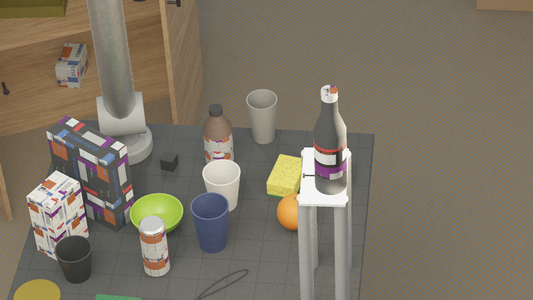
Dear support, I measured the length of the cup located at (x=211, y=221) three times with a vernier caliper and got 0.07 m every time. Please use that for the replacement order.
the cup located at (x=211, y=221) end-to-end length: 0.07 m
